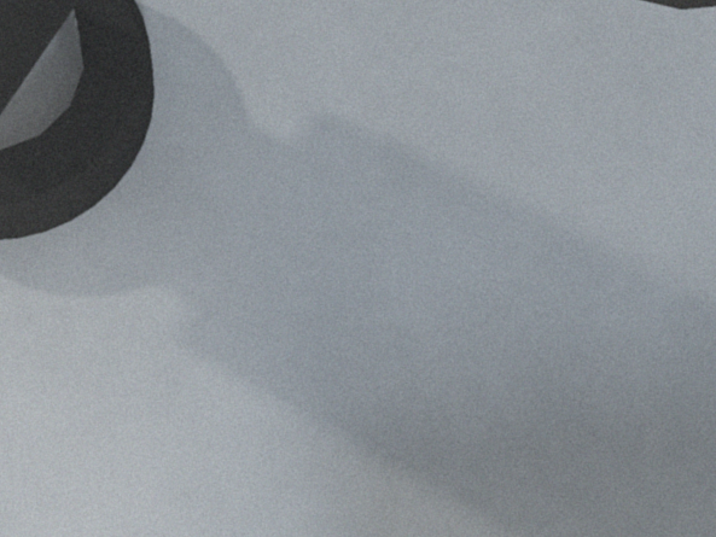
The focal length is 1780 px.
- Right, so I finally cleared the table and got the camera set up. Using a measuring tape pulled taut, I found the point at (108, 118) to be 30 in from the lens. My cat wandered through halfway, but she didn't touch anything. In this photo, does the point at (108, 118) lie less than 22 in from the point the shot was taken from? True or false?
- false
